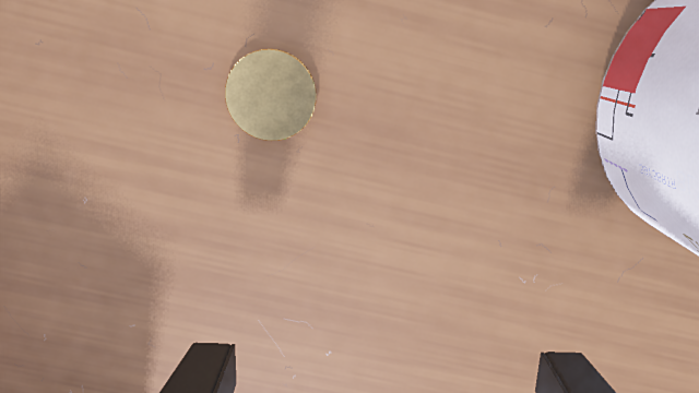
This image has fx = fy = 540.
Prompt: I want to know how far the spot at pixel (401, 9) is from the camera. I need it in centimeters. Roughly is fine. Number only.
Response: 12

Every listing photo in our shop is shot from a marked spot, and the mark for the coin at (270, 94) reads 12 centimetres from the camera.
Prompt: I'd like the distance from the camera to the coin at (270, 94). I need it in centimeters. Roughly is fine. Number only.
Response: 12

